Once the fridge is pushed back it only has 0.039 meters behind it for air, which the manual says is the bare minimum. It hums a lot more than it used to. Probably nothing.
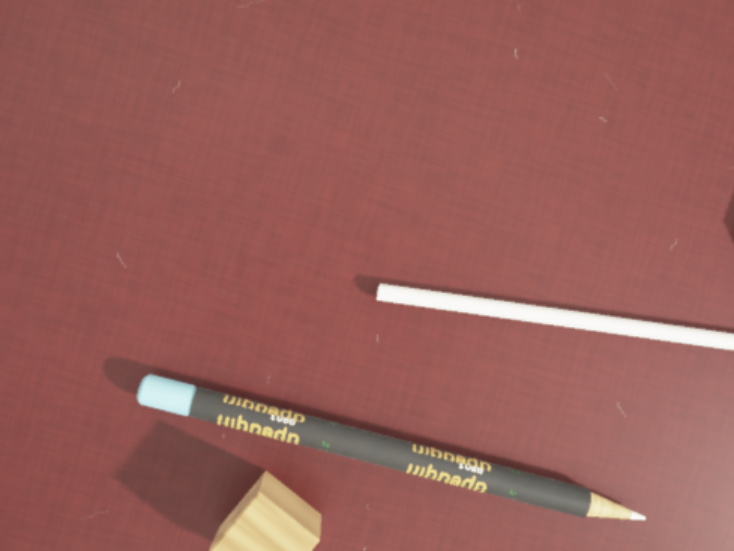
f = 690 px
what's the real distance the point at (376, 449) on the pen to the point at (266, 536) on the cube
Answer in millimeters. 37
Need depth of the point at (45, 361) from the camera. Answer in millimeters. 197
